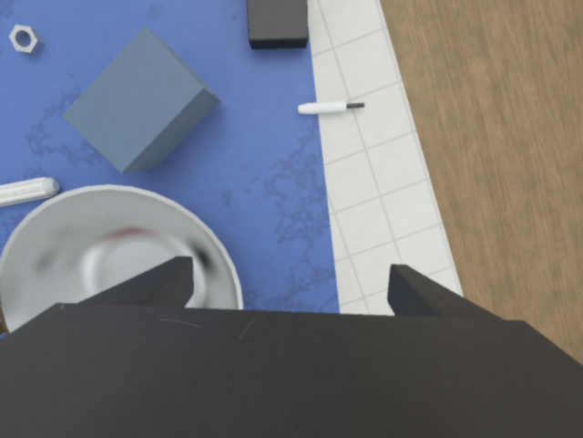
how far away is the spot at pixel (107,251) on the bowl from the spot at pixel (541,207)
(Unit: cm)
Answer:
125 centimeters
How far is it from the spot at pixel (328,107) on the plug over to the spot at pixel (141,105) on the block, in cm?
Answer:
12.3 centimeters
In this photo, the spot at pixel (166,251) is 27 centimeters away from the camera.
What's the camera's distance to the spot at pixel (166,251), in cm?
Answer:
27 centimeters
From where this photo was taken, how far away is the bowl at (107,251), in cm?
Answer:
26.9 centimeters
